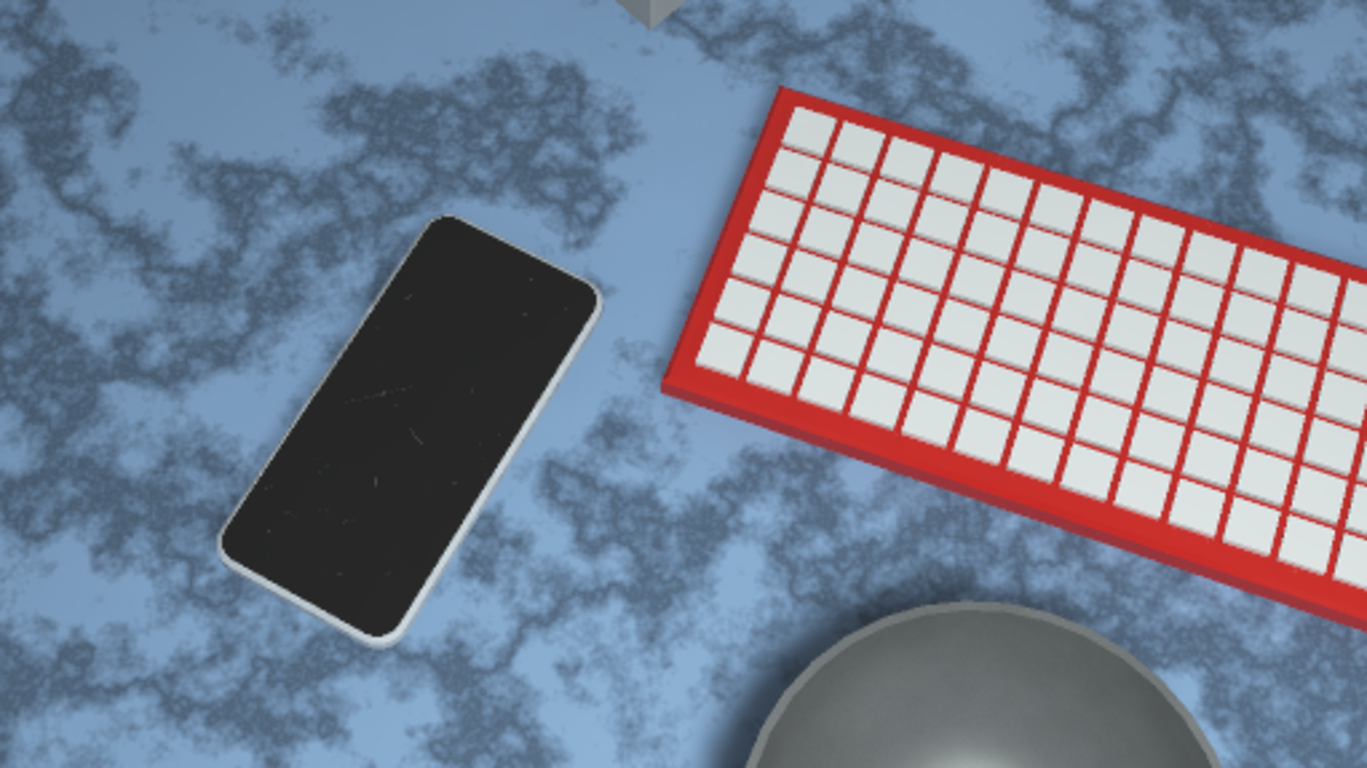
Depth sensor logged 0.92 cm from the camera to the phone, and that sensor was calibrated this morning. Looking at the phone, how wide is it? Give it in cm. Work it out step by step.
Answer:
0.92 cm can't be right, so I'll go by the picture.
Depth: about 92.3 cm
Endpoints: (323, 372), (499, 481)
Size in pixels = sqrt((499 - 323)^2 + (481 - 372)^2) = 207 px
Focal length: about 2620 px
Actual size = depth * size in pixels / focal length = 92.3 * 207 / 2620 = 7.3 cm
